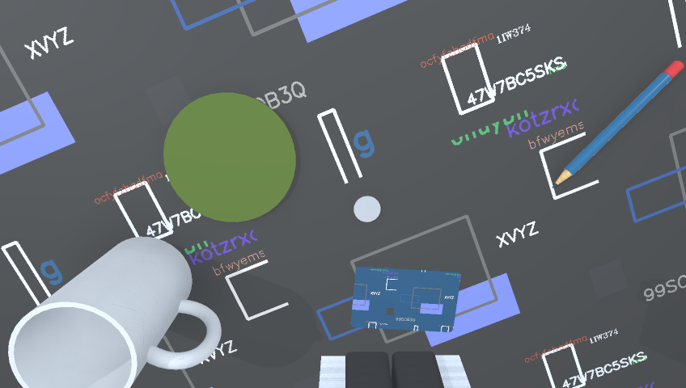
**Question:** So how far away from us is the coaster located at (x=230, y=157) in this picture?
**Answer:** 336 millimeters.

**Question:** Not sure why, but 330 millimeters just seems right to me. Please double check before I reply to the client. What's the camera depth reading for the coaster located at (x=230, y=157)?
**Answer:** 336 millimeters.

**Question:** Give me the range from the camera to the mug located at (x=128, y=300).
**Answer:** 270 millimeters.

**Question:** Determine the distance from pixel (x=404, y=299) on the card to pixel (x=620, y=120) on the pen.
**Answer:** 213 millimeters.

